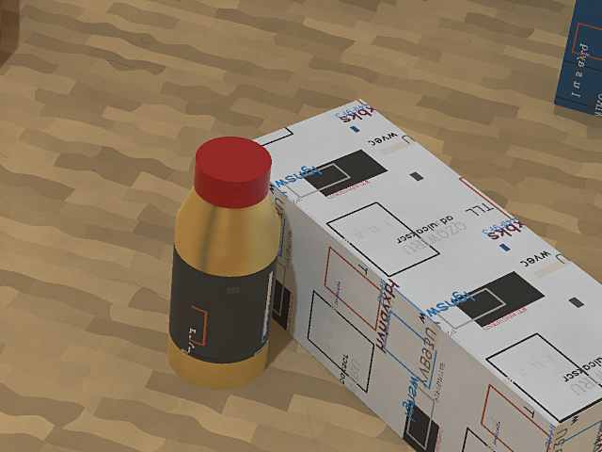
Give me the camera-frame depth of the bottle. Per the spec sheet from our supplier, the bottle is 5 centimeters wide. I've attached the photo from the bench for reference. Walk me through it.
True size = 5.0 cm (your figure)
Edge pixels: (173, 259), (276, 266)
Size in pixels = √((276 - 173)² + (266 - 259)²) = 103 px
Focal length ≈ 1790 px
Distance = focal length · true size / size in pixels = 1790 · 5.0 / 103 = 86.9 cm
